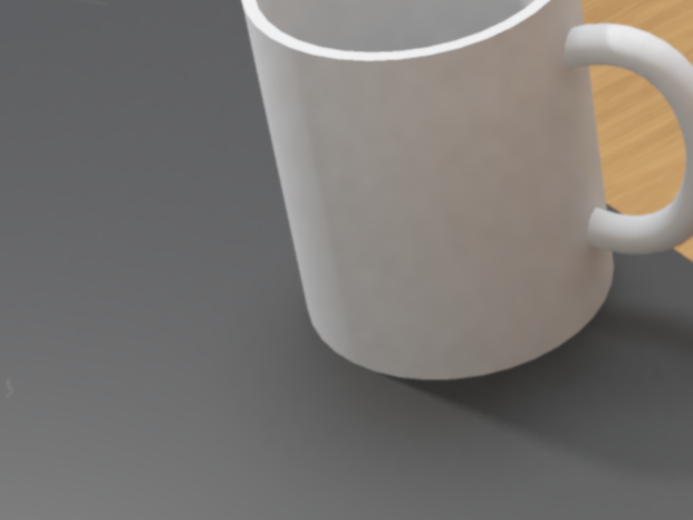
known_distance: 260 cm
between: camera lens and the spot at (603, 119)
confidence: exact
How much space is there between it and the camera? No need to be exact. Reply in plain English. Relative to the camera, the spot at (603, 119) sits at a depth of 260 cm.
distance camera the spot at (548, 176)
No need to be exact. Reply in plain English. The distance from the camera to the spot at (548, 176) is 84 cm.
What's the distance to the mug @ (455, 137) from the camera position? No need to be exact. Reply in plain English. The distance between the lens and the mug @ (455, 137) is 81 cm.
